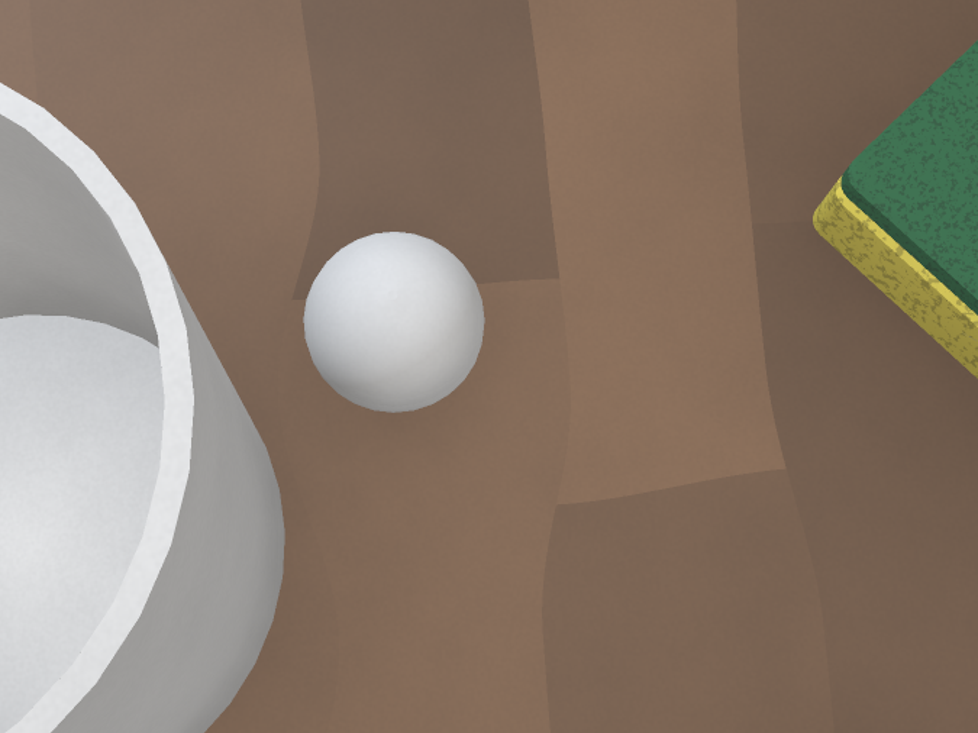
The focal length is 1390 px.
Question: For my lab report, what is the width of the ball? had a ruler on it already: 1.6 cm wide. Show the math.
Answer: Physical size ≈ 1.6 cm (from the question)
Answer: 1.6 cm
